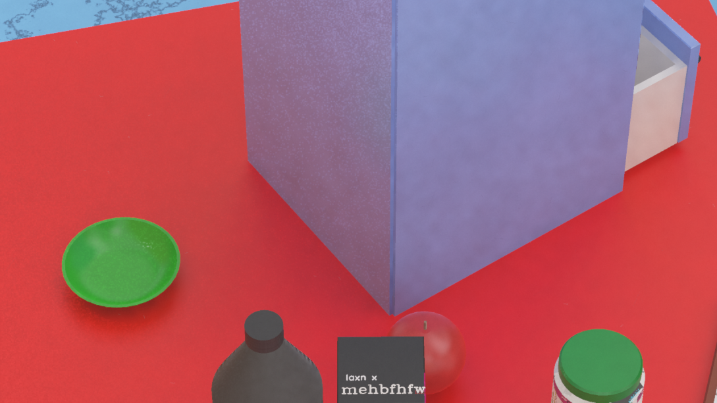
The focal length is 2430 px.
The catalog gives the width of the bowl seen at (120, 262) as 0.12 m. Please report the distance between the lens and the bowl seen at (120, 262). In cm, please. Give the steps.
Actual span: about 12.0 cm (your figure)
Edge pixels: (62, 262), (180, 262)
Span in the image = 180 - 62 = 118 px
Depth = focal length * actual span / span in the image = 2430 * 12.0 / 118 = 247.1 cm
